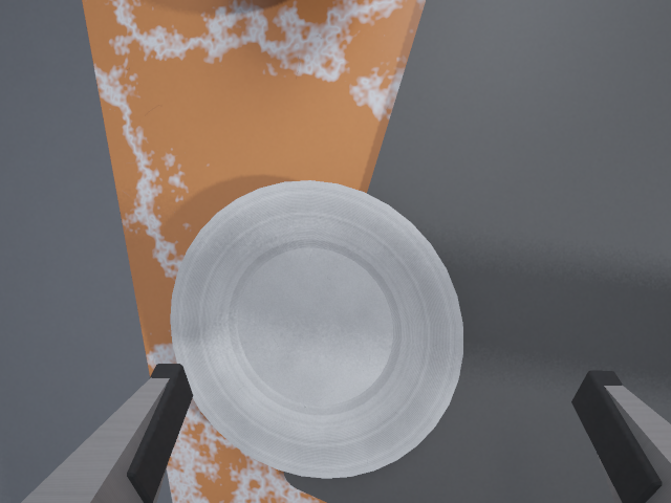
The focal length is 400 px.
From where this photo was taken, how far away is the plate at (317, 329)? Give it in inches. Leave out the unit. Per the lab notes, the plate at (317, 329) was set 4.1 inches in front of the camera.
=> 4.1
